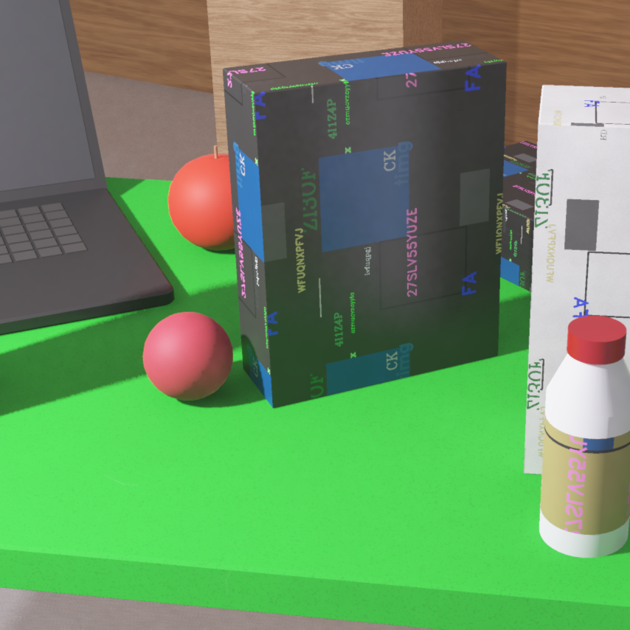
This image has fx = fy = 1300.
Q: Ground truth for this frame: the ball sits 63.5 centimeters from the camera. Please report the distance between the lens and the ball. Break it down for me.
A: Distance from the camera = 63.5 cm (from the question)
So the depth is 63.5 cm.
